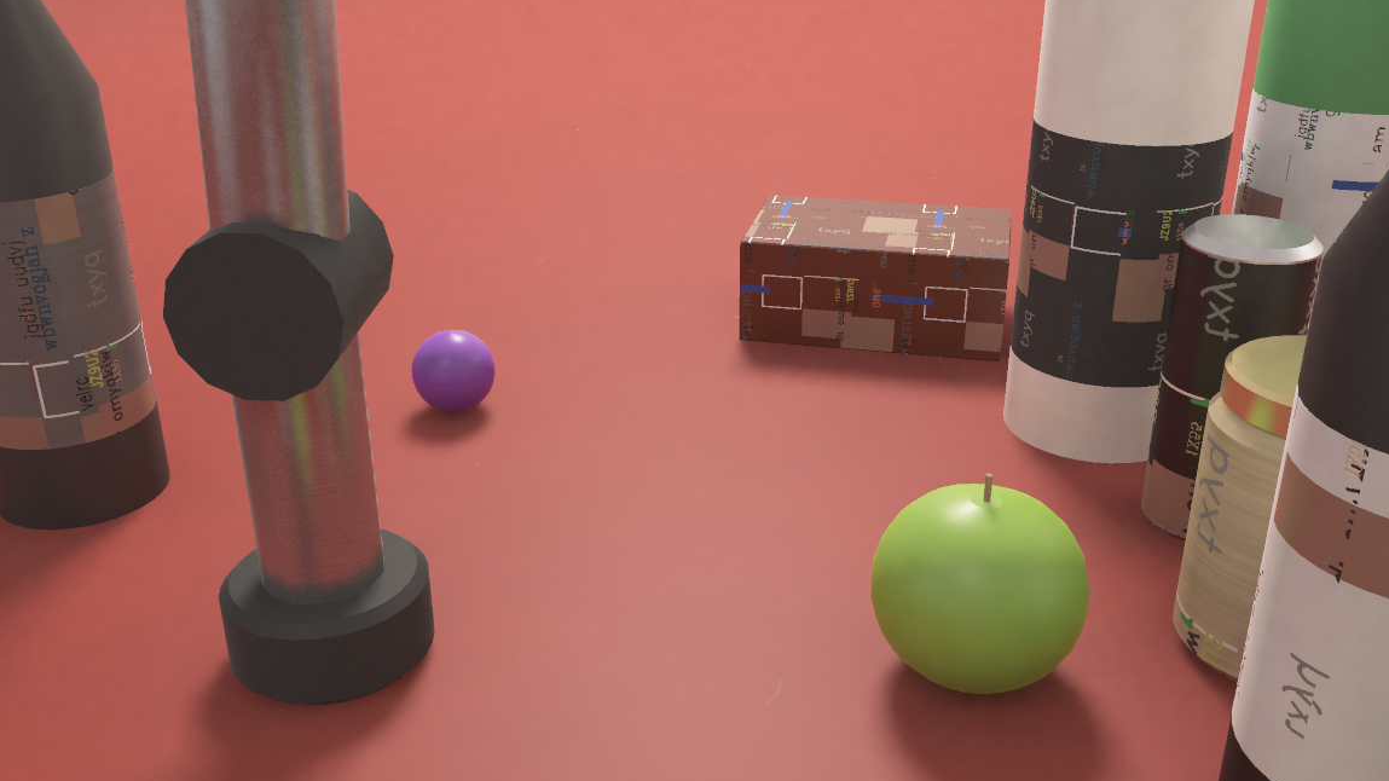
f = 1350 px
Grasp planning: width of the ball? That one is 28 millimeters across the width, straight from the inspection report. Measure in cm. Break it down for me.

Real size = 2.8 cm (from the question)
No estimate is needed, so the answer is 2.8 cm.
